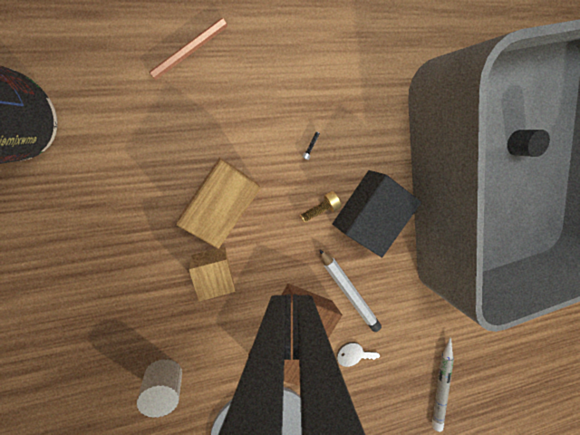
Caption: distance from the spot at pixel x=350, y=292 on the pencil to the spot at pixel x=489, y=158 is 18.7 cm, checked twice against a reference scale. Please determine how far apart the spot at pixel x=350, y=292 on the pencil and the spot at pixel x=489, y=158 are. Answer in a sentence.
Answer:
It comes to 18.7 cm.
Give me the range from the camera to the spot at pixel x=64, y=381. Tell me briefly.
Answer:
25.2 cm.
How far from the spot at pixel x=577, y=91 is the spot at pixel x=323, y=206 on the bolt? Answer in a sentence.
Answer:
It comes to 28.1 cm.
